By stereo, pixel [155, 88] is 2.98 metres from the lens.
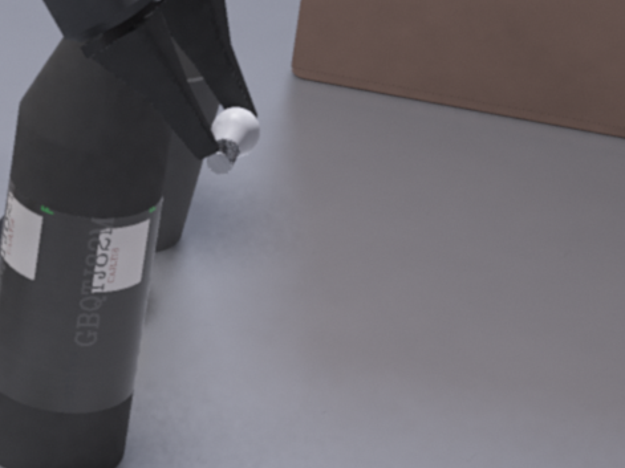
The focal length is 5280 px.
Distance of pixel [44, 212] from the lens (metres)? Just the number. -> 3.32
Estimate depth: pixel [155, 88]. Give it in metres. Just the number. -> 2.98
